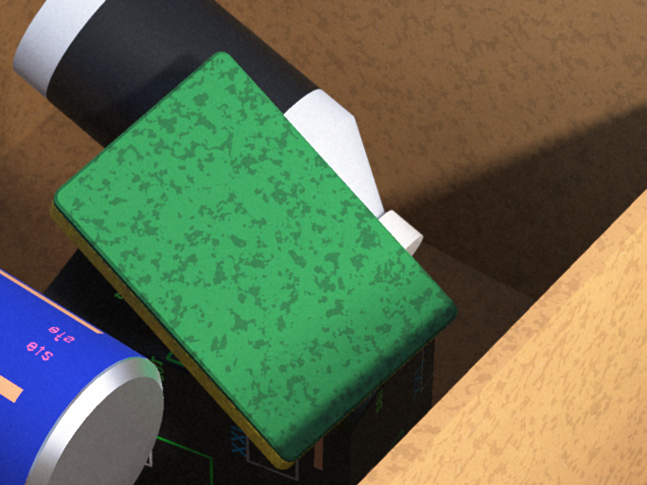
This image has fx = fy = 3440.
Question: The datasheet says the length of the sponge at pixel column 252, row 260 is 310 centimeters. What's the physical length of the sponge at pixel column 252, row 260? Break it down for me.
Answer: 310 centimeters can't be right, so I'll go by the picture.
Depth ≈ 107.3 cm
Endpoints: (131, 125), (371, 393)
Apparent span = sqrt((371 - 131)^2 + (393 - 125)^2) = 360 px
Real span = depth * apparent span / focal length = 107.3 * 360 / 3440 = 11.2 cm
